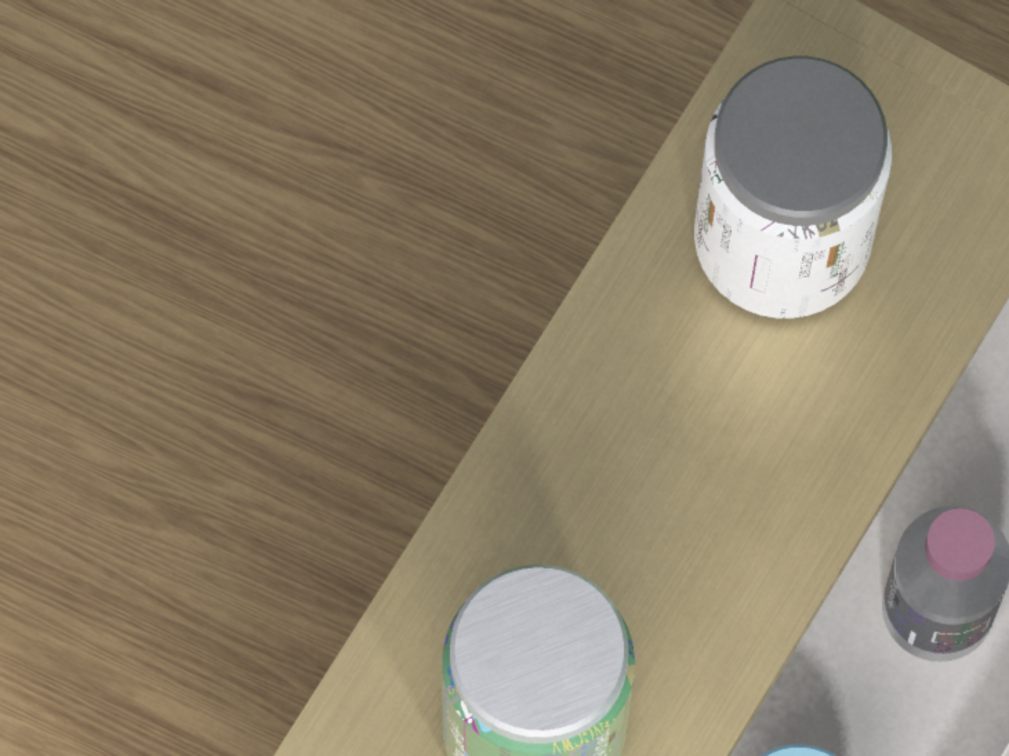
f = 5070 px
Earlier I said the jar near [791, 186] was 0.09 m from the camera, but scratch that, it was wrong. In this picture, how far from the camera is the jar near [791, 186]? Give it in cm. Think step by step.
Actual size: about 7.7 cm
Opposite edges: (703, 169), (881, 204)
Apparent size = sqrt((881 - 703)^2 + (204 - 169)^2) = 181 px
Distance from the camera = focal length * actual size / apparent size = 5070 * 7.7 / 181 = 215.7 cm
